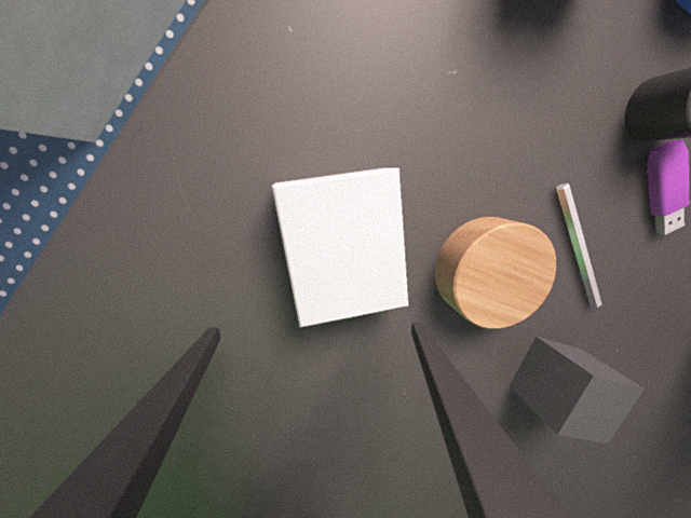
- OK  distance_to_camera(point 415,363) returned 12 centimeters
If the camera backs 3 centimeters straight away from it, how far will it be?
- 15 centimeters.
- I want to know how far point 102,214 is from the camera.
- About 8.6 centimeters.
